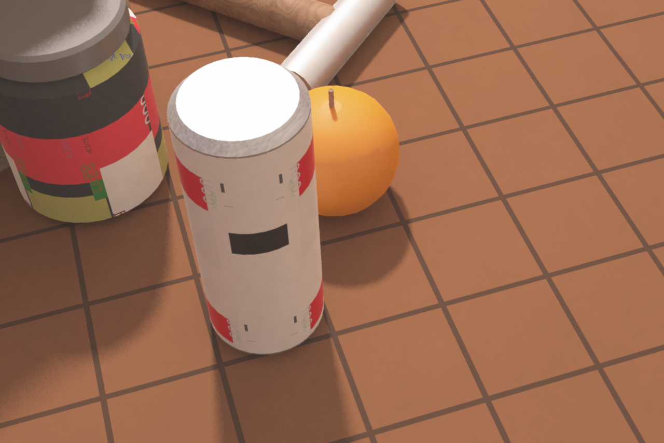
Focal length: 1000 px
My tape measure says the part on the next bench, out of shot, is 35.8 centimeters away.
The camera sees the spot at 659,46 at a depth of 58.2 centimeters.
